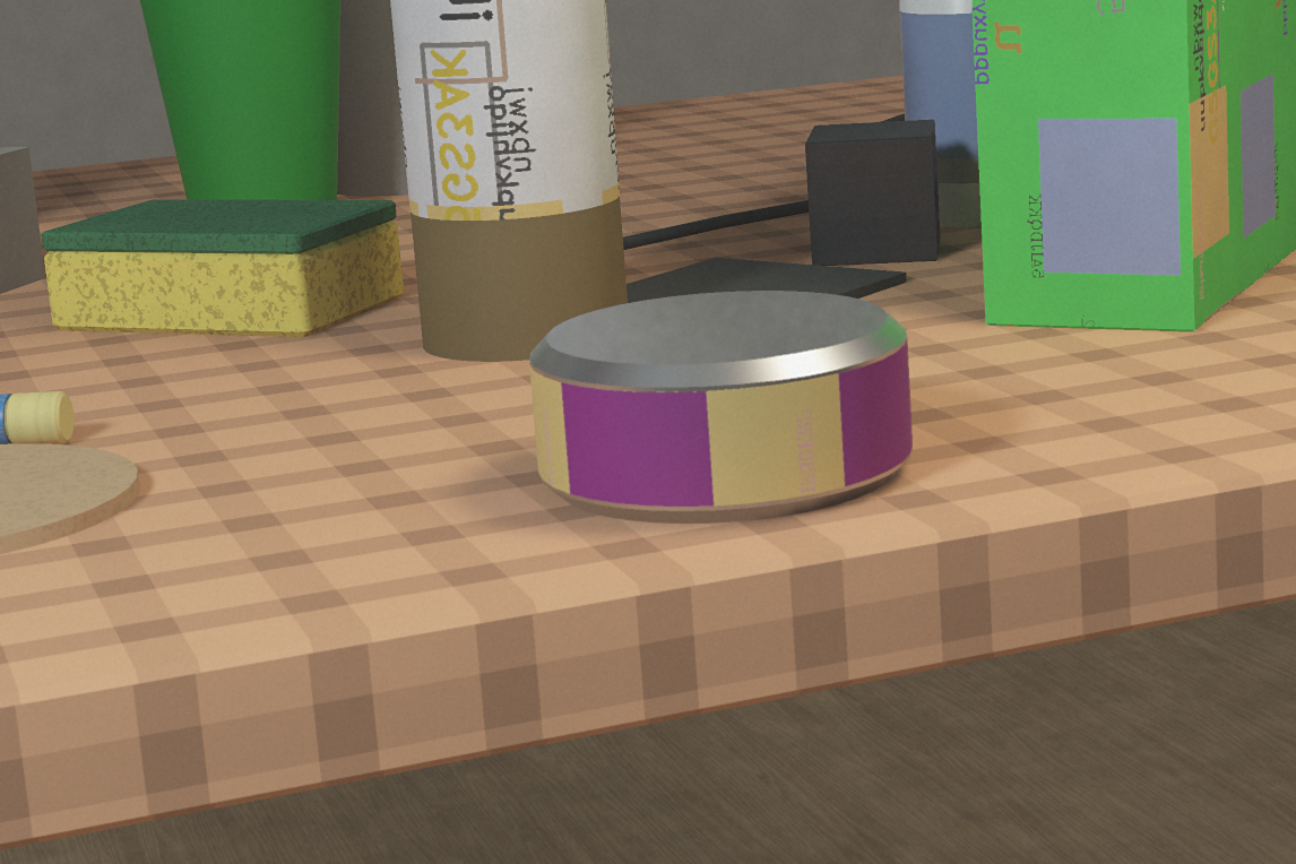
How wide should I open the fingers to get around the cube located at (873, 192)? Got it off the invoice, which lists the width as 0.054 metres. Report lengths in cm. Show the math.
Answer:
Physical size = 5.4 cm, as given
No estimate is needed, so the answer is 5.4 cm.
